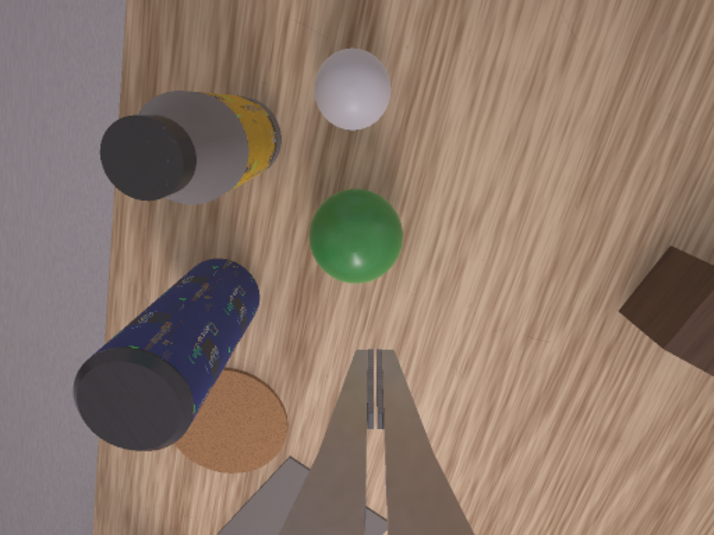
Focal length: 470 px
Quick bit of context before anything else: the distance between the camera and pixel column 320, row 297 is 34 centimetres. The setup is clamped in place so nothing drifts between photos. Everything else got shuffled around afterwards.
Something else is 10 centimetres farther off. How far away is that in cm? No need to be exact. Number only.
44
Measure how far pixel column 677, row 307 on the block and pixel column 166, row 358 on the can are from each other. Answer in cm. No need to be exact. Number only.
29
